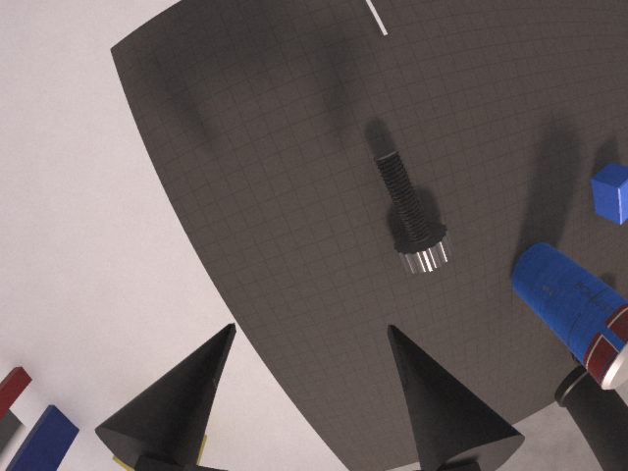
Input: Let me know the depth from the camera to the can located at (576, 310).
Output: 133 mm.
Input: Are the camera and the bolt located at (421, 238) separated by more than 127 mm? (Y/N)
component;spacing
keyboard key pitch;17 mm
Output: Y.
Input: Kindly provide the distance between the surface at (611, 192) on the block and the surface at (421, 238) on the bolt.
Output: 194 mm.
